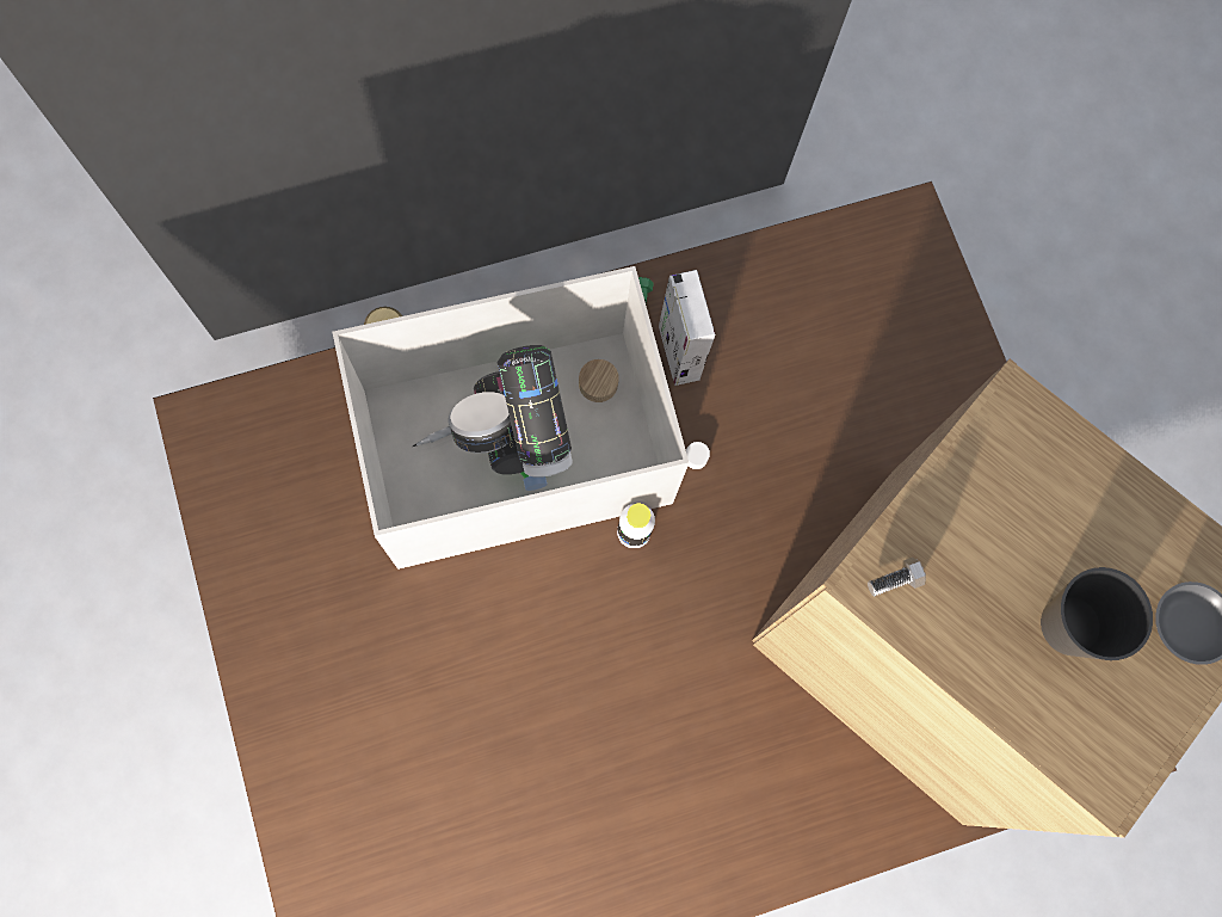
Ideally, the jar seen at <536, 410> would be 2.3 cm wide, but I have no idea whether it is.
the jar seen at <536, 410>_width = 6.4 cm
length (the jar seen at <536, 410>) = 15.9 cm
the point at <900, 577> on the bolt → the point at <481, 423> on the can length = 57.1 cm
